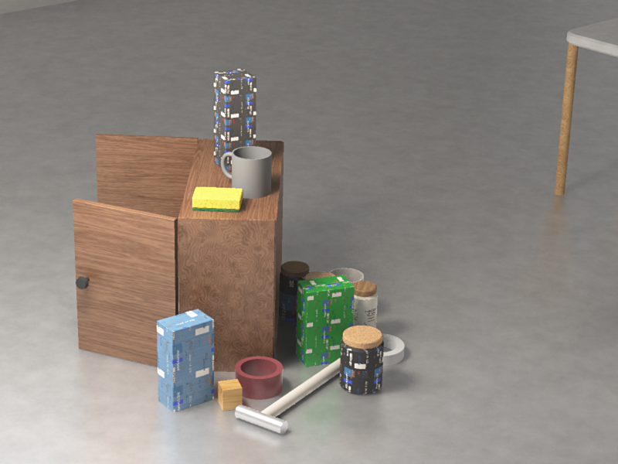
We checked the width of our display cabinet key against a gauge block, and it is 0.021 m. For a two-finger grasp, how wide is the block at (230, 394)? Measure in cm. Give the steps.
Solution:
Depth ≈ 302.4 cm
Endpoints: (218, 395), (241, 394)
Apparent size = √((241 − 218)² + (395 − 394)²) = 23 px
Focal length ≈ 1510 px
Physical size = depth × apparent size ÷ focal length = 302.4 × 23 ÷ 1510 = 4.6 cm
